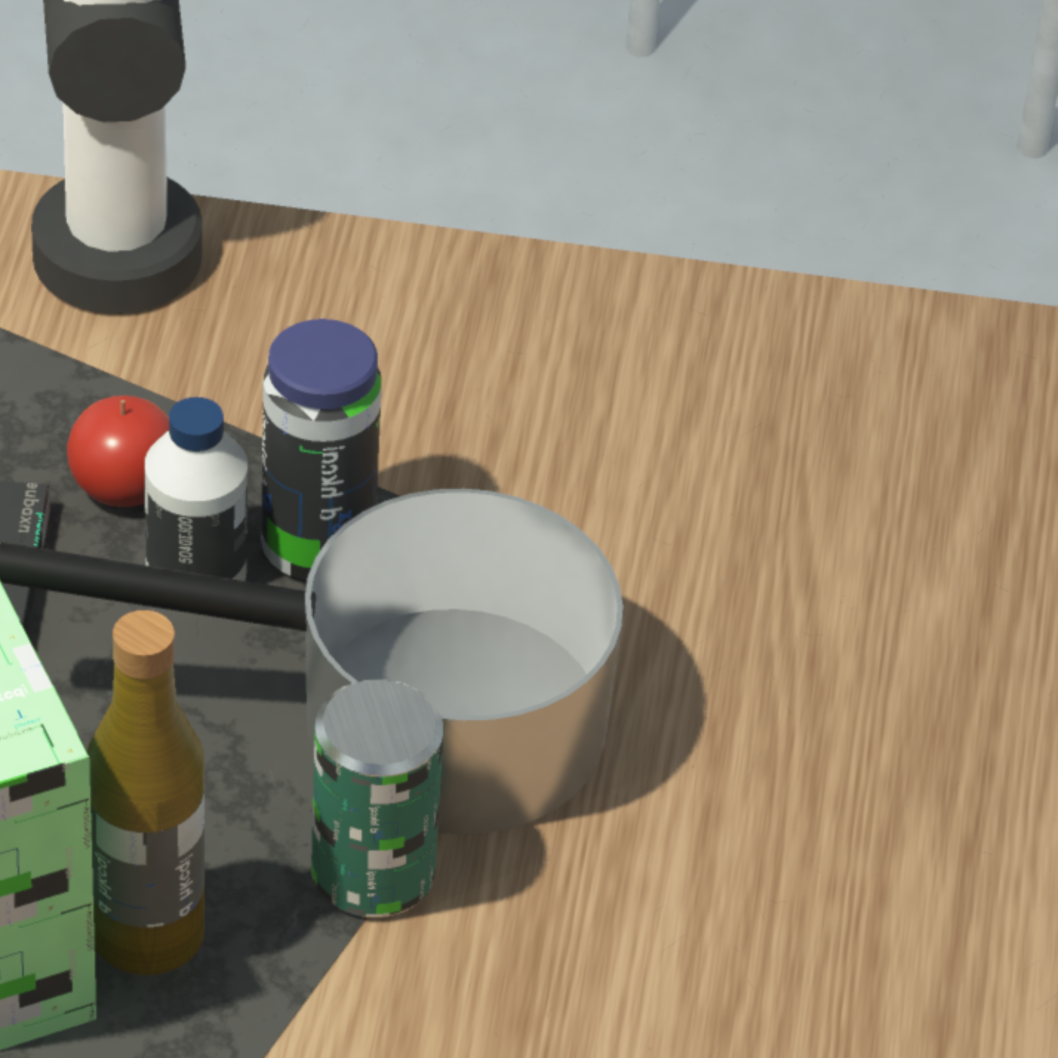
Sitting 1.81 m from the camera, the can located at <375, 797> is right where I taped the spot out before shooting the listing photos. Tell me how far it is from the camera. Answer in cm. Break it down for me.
Distance = 181.0 cm, as given
So the depth is 181.0 cm.
